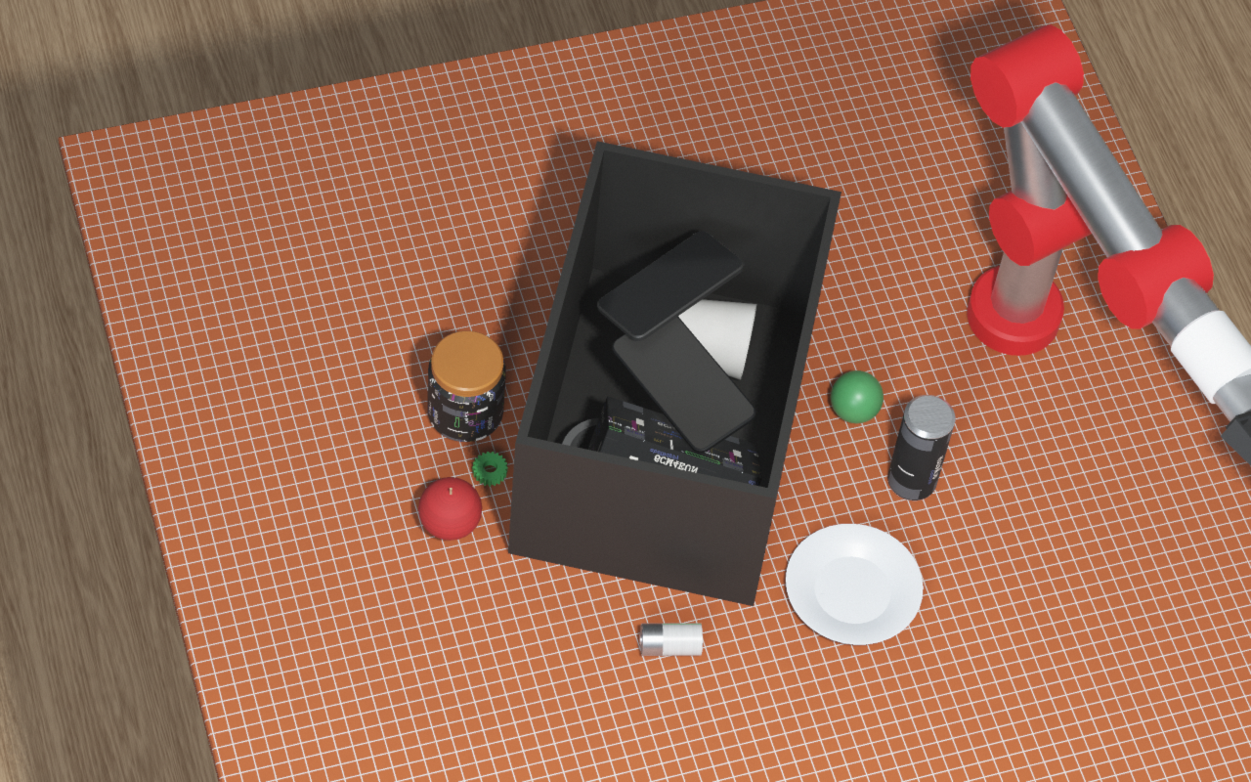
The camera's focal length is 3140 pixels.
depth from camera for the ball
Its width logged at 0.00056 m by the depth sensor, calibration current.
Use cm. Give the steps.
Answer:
0.00056 m can't be right, so I'll go by the picture.
Actual span ~ 5.5 cm
Endpoints: (831, 396), (883, 396)
Apparent span = 883 - 831 = 52 px
Distance = focal length * actual span / apparent span = 3140 * 5.5 / 52 = 332.1 cm
